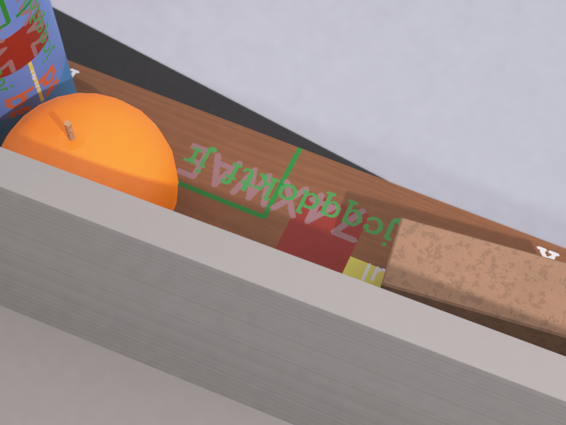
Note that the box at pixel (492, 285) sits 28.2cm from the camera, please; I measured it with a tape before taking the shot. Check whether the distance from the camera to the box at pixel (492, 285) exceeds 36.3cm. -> no
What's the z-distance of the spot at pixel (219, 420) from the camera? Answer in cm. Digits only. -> 29.2
